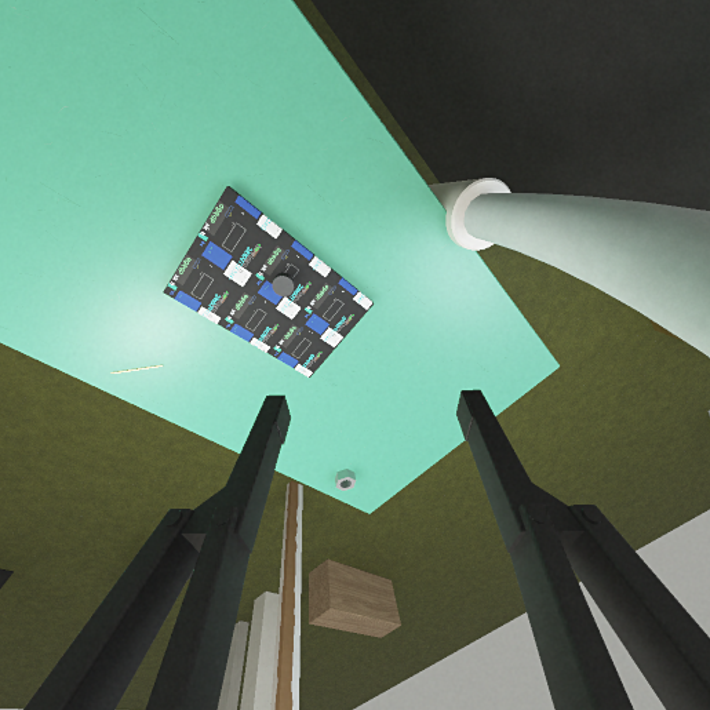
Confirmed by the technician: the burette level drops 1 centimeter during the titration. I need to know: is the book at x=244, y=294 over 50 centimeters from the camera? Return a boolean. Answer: false
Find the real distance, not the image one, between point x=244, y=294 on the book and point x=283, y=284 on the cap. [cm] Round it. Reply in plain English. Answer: Somewhere around 6 centimeters.
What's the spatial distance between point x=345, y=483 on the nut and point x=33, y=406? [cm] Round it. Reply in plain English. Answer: About 146 centimeters, straight-line.
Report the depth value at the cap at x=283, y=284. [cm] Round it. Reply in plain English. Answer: It's 36 centimeters away.
